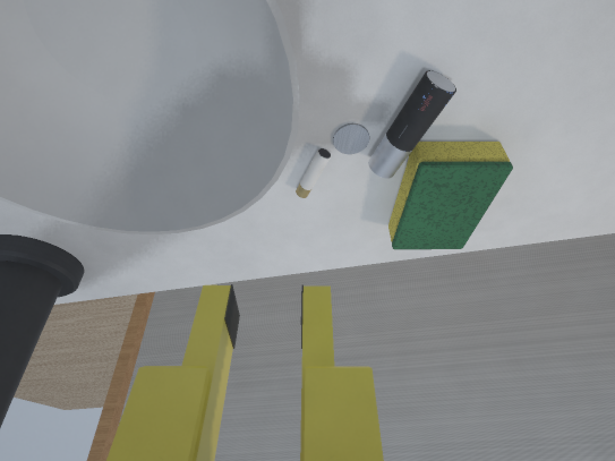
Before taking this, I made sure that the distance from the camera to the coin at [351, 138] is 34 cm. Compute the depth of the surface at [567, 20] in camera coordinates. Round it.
26 cm.

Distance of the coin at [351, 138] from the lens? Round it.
34 cm.

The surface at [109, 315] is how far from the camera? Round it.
348 cm.

